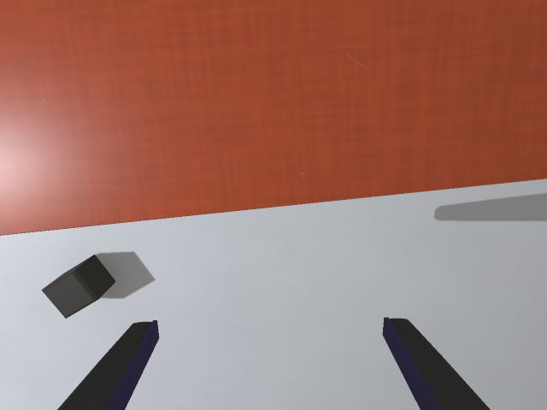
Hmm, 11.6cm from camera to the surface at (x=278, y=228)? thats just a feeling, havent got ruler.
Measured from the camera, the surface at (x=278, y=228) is 18.6cm away.
